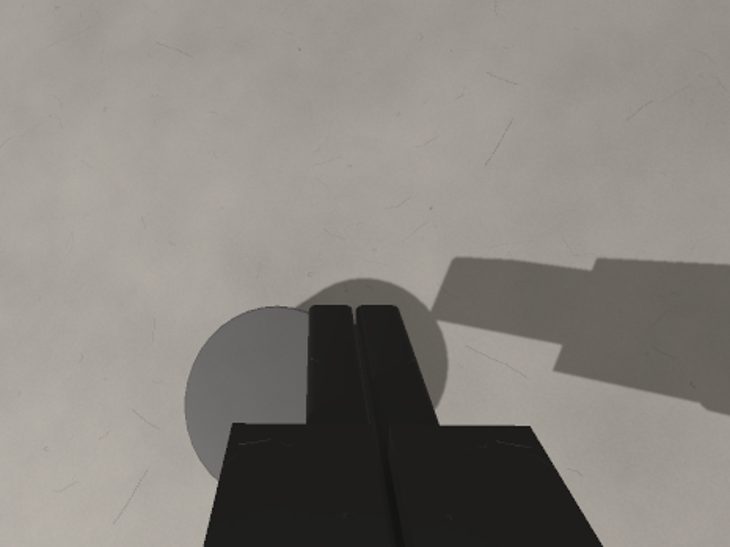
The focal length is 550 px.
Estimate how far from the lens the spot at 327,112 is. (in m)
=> 0.207 m.
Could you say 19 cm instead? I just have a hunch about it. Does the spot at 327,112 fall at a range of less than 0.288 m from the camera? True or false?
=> True.
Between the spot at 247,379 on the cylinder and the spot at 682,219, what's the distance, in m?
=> 0.145 m.
